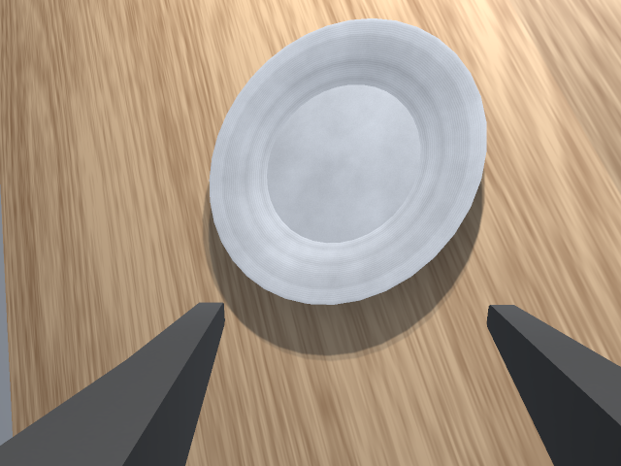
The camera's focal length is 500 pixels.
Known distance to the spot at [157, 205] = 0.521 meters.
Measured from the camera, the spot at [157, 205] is 0.521 meters away.
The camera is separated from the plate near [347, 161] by 0.427 meters.
